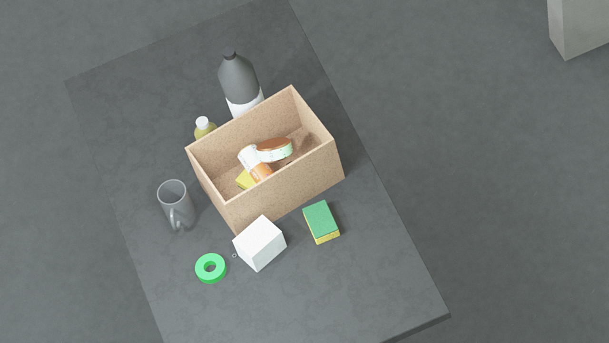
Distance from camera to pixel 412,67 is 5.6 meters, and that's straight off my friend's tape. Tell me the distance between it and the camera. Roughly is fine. 5.6 meters
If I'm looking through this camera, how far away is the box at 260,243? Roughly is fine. 4.2 meters
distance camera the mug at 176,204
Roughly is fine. 4.3 meters
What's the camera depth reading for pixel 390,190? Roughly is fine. 5.3 meters
